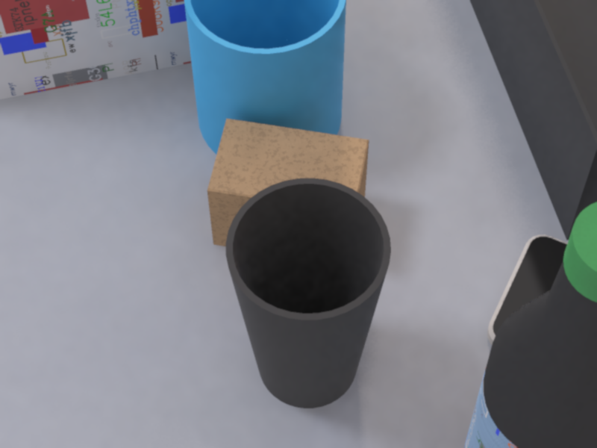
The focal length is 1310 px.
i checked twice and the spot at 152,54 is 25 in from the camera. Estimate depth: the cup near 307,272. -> 21.2 in.
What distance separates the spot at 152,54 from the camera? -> 25 in.
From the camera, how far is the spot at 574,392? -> 15.8 in.
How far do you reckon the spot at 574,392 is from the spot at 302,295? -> 6.8 in.
